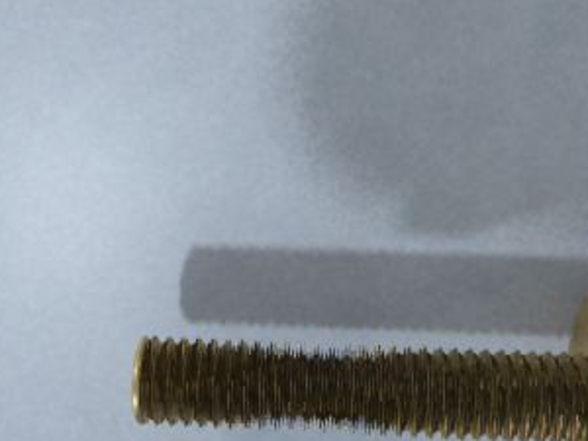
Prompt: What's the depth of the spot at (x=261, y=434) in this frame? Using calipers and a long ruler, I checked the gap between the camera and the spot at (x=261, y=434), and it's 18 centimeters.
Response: It's 18 centimeters, as stated.

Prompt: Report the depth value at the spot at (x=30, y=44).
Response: 14.6 centimeters from the camera.

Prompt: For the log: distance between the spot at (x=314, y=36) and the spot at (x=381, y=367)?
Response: It comes to 5.5 centimeters.

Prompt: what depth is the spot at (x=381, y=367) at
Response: It's 14.5 centimeters away.

